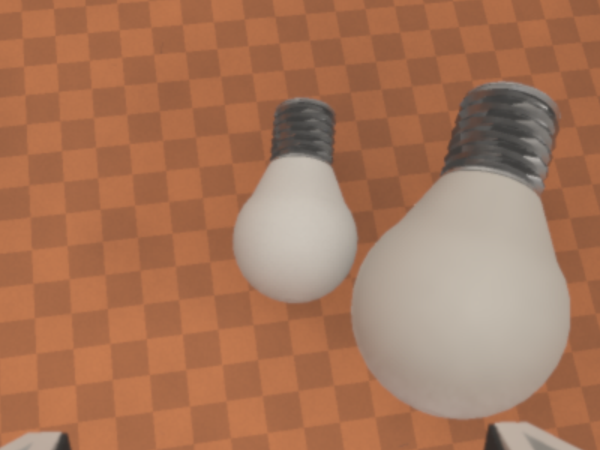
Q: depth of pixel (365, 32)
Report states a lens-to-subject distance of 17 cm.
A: 17 cm
